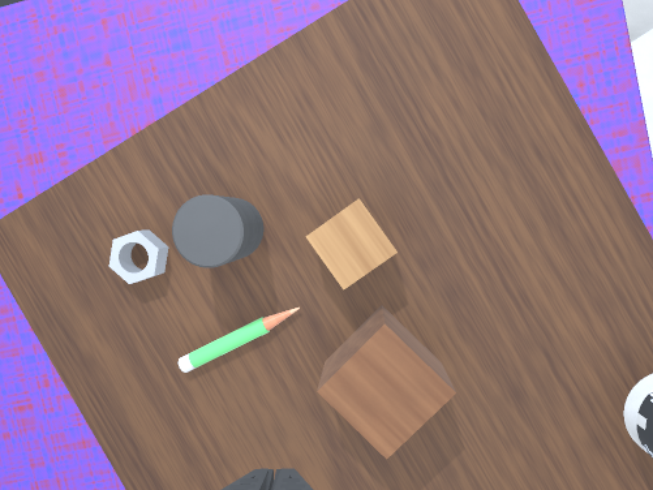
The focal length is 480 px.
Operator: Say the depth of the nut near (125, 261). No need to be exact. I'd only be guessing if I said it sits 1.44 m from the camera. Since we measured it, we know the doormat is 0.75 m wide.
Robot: 0.33 m
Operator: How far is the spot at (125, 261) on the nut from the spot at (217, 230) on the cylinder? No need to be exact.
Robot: 0.1 m
